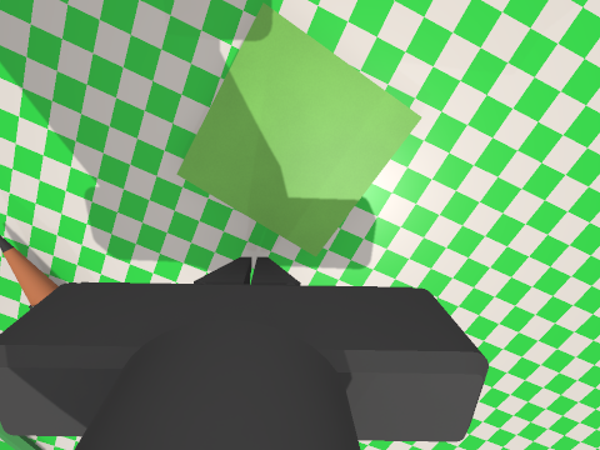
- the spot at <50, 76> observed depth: 132mm
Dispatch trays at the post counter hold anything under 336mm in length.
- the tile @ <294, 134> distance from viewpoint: 141mm
